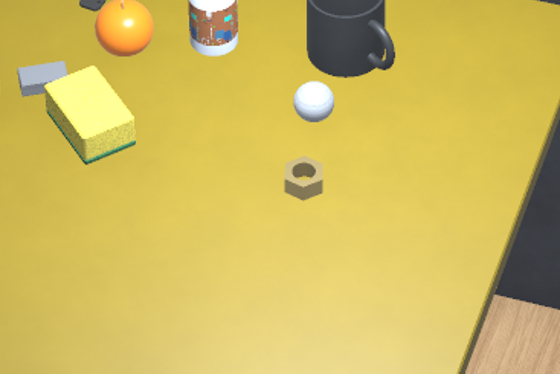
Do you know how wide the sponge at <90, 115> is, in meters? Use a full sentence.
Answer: The physical width of the sponge at <90, 115> comes out to 0.07 meters.
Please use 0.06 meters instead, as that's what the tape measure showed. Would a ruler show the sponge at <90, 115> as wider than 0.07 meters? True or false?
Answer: False.
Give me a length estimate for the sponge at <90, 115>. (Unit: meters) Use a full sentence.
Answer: Along its longest axis, the sponge at <90, 115> measures 0.09 meters.
